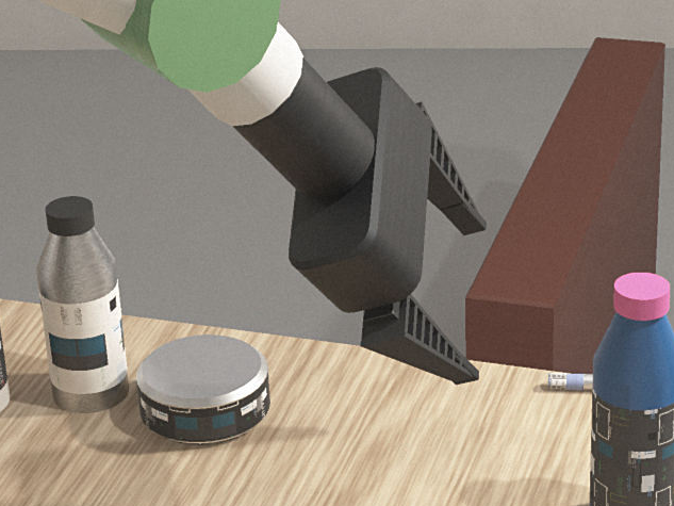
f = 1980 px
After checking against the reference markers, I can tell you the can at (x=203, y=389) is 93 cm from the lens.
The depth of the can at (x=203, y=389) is 93 cm.
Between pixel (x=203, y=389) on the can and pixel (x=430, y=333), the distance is 19 cm.
